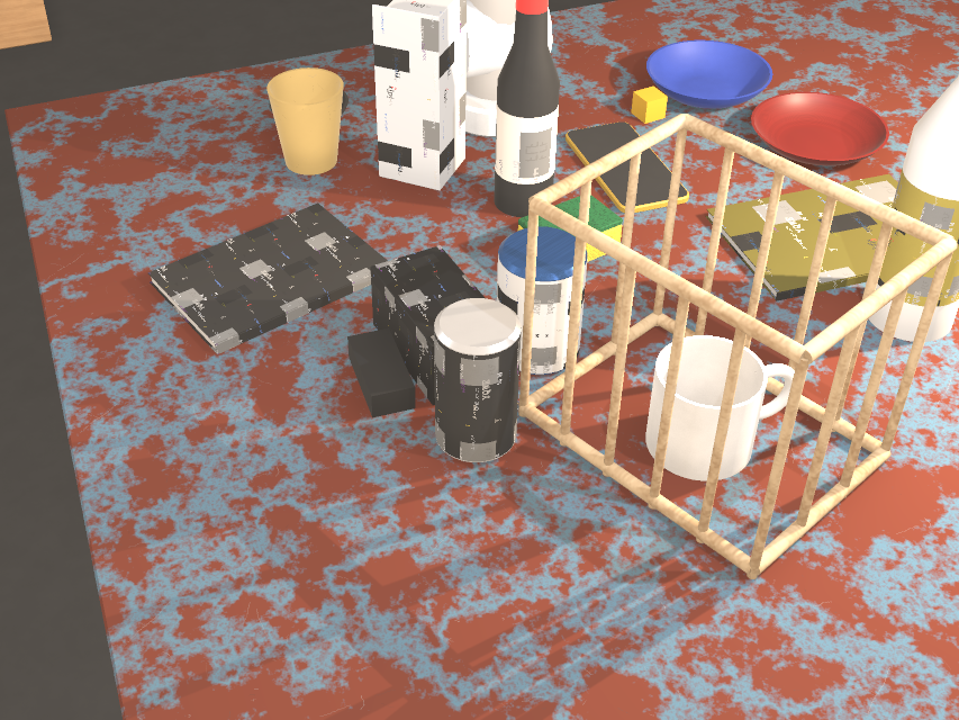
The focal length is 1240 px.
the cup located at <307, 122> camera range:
127.5 cm
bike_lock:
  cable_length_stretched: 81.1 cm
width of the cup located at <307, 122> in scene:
6.8 cm
